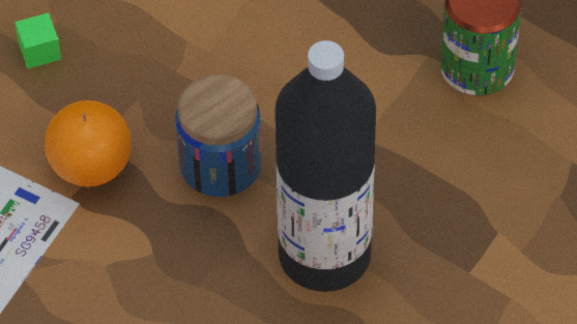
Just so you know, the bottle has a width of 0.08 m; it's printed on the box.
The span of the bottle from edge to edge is 0.08 m.
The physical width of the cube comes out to 0.03 m.
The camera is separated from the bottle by 1.99 m.
